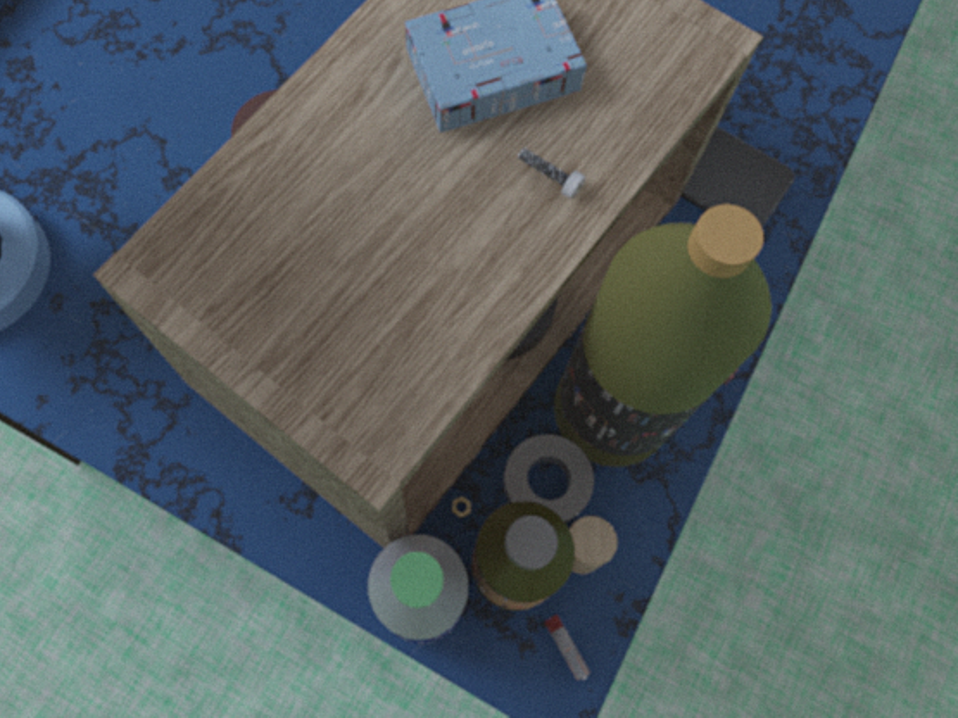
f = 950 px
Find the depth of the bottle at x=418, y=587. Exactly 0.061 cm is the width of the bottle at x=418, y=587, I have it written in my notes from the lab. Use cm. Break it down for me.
0.061 cm can't be right, so I'll go by the picture.
Physical size ≈ 6.1 cm
Endpoints: (382, 551), (455, 624)
Apparent size = √((455 - 382)² + (624 - 551)²) = 103 px
Distance from the camera = focal length · physical size / apparent size = 950 · 6.1 / 103 = 56.3 cm
